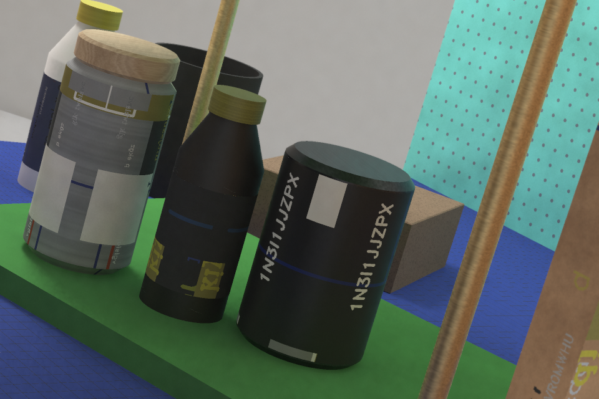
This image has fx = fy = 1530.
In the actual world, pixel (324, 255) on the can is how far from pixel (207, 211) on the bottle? 71 millimeters
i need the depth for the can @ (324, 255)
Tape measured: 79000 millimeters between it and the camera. That 79000 millimeters doesn't fit this picture. I'd estimate 813 millimeters.
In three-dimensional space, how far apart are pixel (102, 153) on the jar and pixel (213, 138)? 68 millimeters
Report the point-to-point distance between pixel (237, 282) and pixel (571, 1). 365 millimeters
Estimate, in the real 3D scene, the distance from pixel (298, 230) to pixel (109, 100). 130 millimeters
